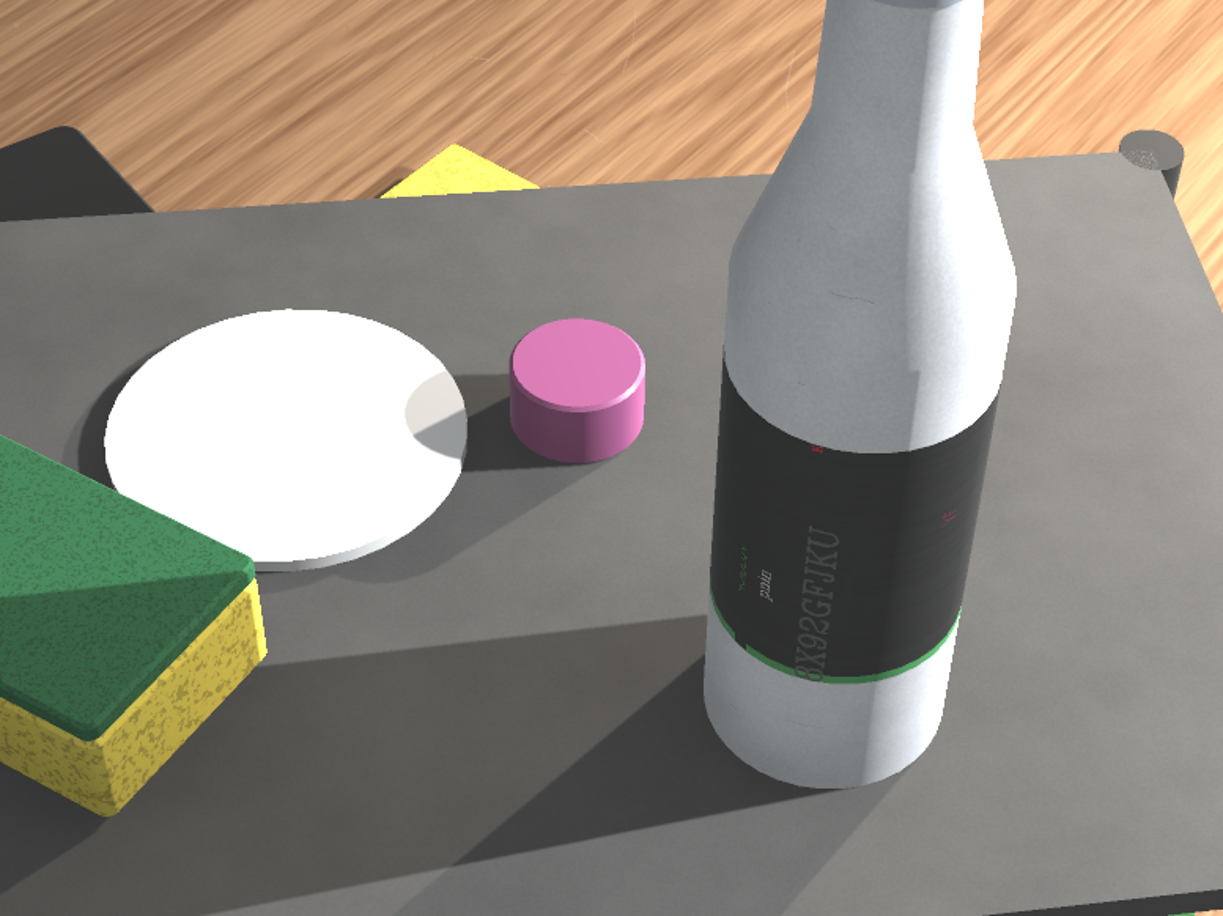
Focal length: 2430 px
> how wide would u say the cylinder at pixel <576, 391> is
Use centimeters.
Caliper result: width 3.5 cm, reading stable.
3.5 cm
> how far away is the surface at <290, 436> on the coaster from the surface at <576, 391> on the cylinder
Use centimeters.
7.8 cm
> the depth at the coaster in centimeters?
65.2 cm
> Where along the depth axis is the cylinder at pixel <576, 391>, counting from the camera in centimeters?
64.5 cm
